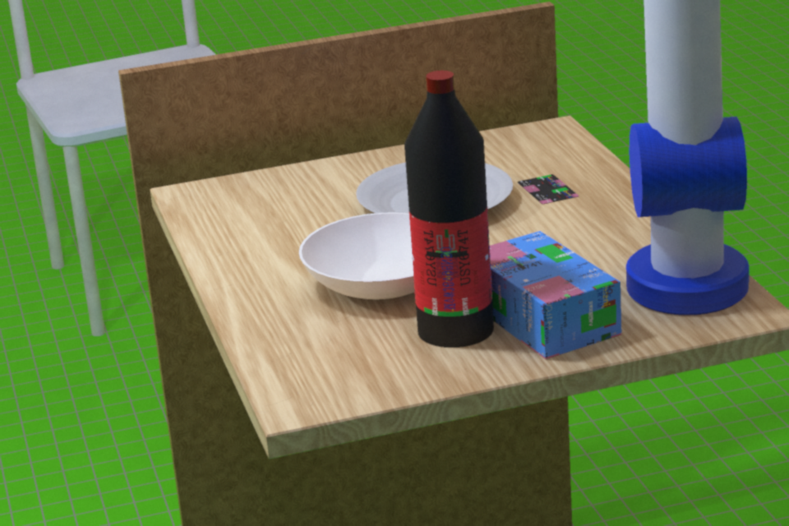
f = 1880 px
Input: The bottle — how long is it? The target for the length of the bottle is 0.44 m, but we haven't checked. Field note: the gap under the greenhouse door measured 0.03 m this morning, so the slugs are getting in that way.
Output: 0.32 m
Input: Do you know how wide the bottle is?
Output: 0.09 m
